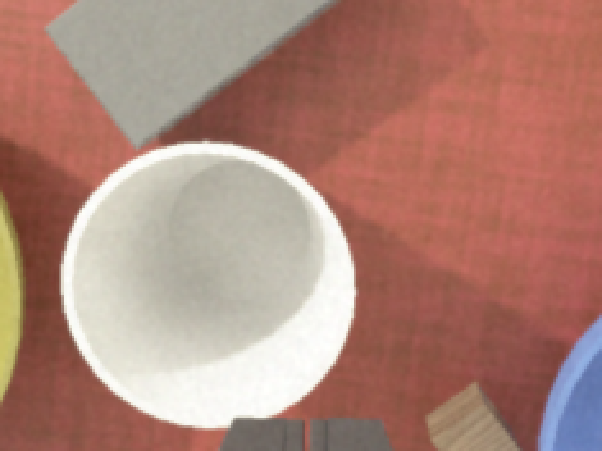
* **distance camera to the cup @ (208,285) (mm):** 391
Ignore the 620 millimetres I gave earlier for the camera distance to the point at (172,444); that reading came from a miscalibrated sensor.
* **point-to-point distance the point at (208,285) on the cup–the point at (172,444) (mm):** 74
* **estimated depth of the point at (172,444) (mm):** 409
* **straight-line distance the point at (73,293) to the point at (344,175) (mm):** 131
